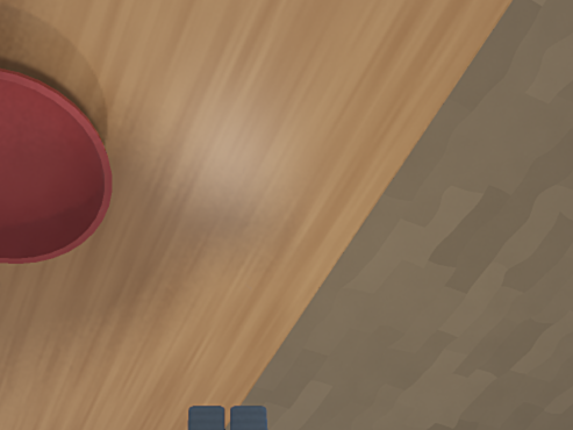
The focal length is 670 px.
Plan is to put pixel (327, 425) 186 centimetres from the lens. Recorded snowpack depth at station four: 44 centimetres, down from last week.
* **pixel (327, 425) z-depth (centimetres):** 138
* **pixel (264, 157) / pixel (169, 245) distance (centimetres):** 6
